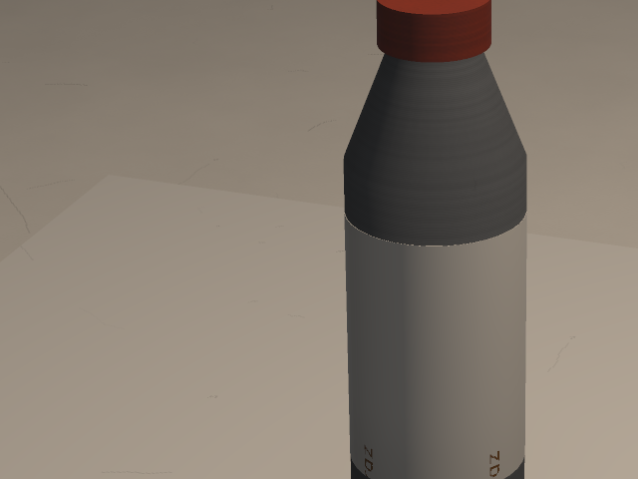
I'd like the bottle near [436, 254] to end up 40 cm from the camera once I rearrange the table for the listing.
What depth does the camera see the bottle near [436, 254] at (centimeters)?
65.6

